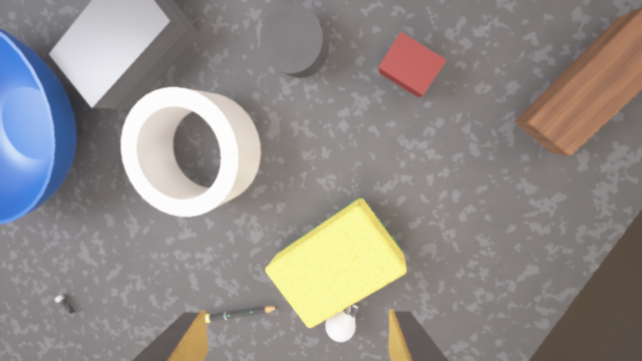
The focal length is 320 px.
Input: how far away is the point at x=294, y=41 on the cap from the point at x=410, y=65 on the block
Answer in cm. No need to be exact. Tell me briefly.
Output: ~9 centimeters
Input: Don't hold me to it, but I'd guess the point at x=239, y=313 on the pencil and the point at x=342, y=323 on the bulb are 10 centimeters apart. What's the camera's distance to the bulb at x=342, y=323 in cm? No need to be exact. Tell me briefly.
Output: Roughly 29 centimeters from the viewpoint.
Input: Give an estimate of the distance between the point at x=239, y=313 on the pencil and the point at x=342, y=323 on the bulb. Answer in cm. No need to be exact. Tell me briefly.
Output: About 11 centimeters.
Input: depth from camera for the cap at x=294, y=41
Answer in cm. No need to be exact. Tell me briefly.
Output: Around 24 centimeters.
